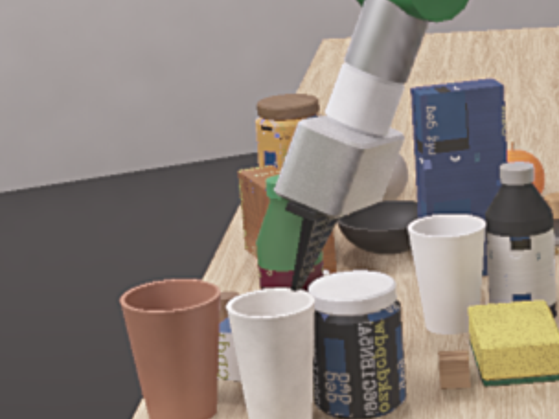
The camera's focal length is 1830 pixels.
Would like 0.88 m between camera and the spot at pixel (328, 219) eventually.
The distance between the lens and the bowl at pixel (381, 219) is 1.94 m.
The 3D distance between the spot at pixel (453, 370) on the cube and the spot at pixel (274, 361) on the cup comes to 0.18 m.
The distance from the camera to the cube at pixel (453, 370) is 1.51 m.
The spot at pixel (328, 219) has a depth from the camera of 1.26 m.
